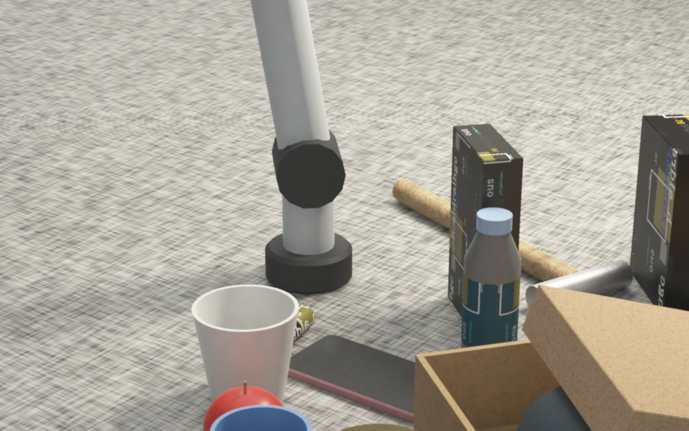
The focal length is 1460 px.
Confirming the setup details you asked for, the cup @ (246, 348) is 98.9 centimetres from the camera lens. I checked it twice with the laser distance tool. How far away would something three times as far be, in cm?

That comes to 296.7 centimetres.

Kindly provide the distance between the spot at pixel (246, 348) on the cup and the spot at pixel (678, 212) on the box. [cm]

36.2 centimetres

